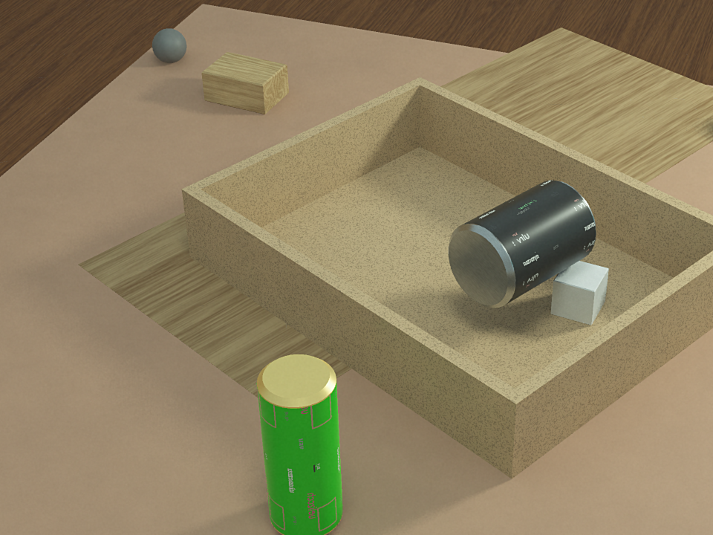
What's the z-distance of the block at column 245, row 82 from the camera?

It's about 55.7 inches away.

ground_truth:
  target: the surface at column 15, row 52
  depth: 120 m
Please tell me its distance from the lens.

Roughly 124.8 inches. The 120 m figure must have the wrong number or unit.

